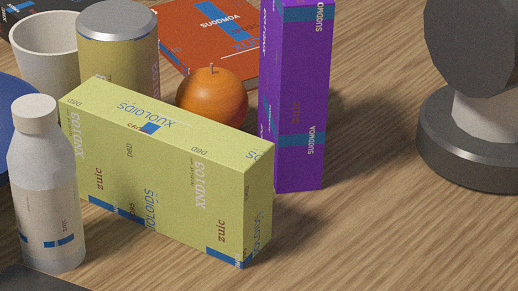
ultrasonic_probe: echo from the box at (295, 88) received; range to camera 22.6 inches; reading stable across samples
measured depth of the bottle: 20.6 inches
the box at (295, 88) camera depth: 22.6 inches
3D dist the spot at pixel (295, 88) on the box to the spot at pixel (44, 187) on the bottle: 6.2 inches
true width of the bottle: 1.4 inches
